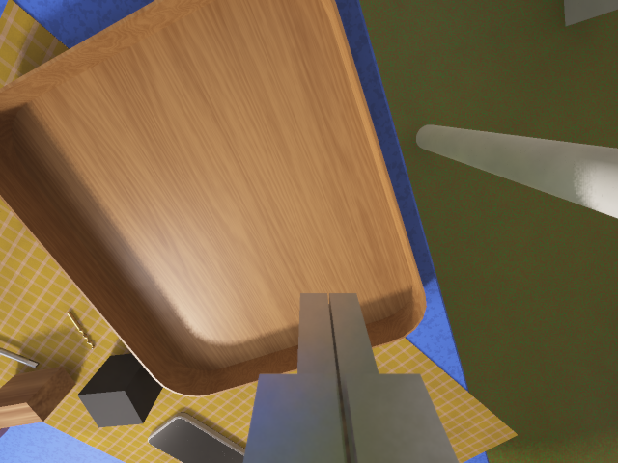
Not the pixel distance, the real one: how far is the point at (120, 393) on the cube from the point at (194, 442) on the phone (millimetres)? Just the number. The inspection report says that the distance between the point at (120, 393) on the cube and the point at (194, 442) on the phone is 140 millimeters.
140
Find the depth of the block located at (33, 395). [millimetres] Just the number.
276
